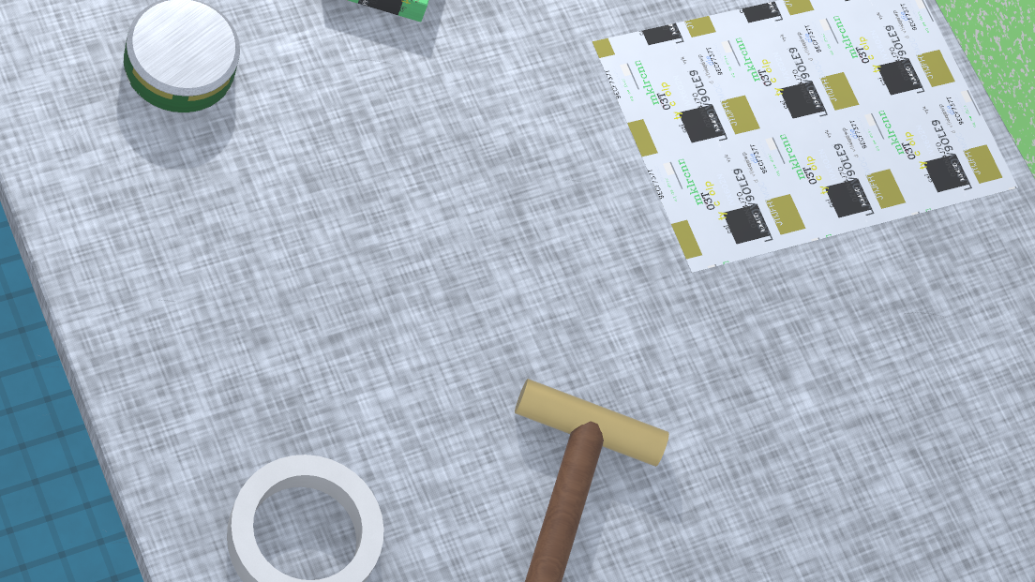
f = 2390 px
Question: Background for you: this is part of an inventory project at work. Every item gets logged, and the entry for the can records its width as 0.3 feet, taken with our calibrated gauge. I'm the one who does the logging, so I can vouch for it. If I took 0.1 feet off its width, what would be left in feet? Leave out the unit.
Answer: 0.2

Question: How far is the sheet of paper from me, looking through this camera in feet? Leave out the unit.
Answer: 6.8

